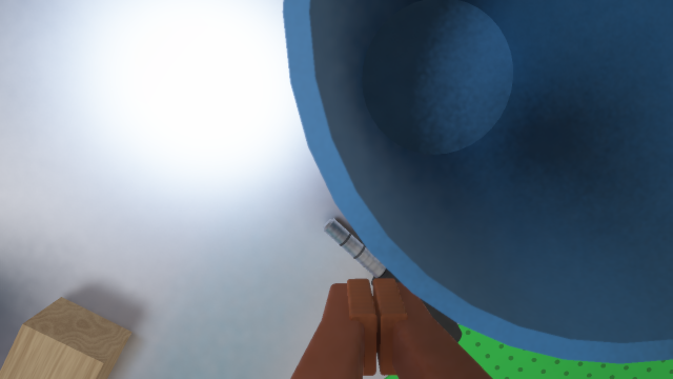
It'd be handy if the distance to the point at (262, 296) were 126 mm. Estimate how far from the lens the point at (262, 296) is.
173 mm
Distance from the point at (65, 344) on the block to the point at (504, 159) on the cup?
168 mm
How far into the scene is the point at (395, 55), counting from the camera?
151 mm
